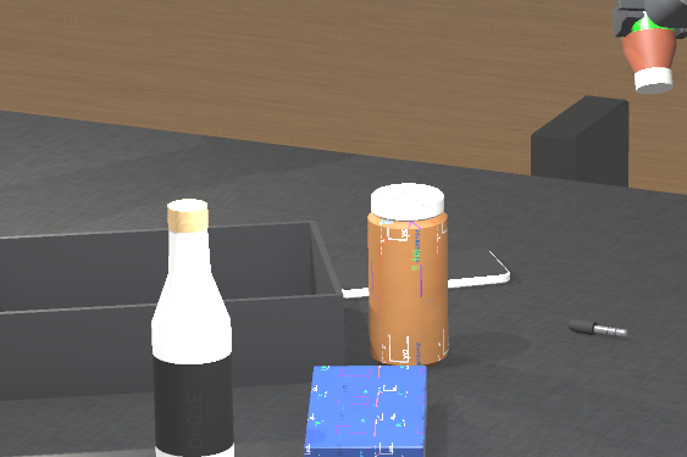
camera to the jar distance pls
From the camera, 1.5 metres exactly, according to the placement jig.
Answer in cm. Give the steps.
Distance from the camera = 150.0 cm (from the question)
So the depth is 150.0 cm.
